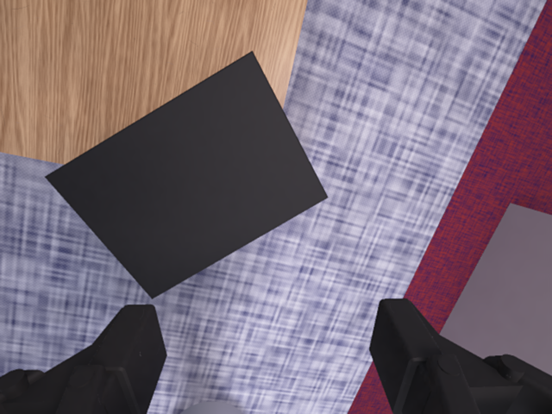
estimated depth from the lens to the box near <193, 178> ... 17.9cm.
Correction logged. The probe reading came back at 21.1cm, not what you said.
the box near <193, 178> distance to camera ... 21.1cm.
